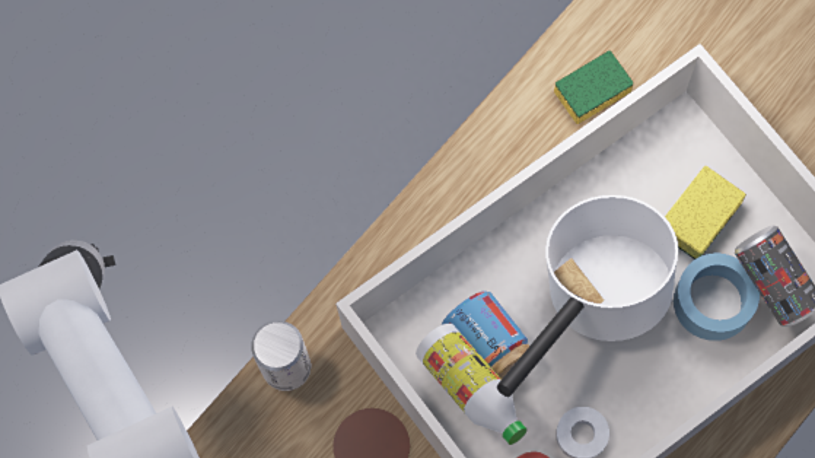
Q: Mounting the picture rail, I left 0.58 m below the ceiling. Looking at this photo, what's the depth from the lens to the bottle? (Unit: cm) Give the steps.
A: True size ≈ 5.9 cm
Edge pixels: (456, 402), (492, 371)
Size in the image = √((492 − 456)² + (402 − 371)²) = 48 px
Focal length ≈ 1580 px
Depth = focal length × true size / size in the image = 1580 × 5.9 / 48 = 194.2 cm
